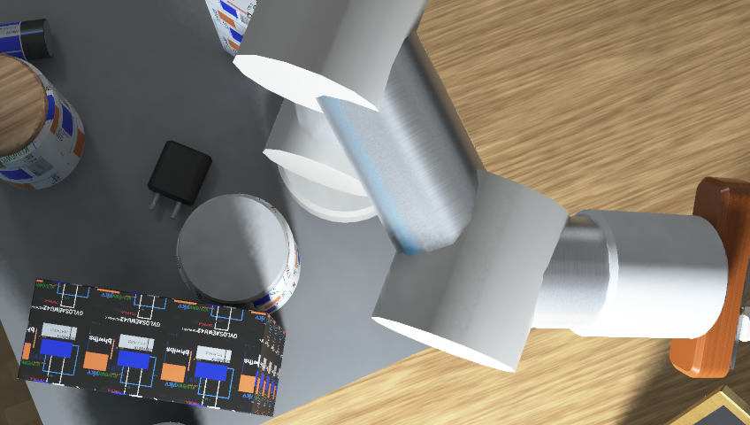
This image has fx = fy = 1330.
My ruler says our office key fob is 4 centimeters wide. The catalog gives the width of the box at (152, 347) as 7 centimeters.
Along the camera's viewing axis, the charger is 114 centimeters out.
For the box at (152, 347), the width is 7 centimeters.
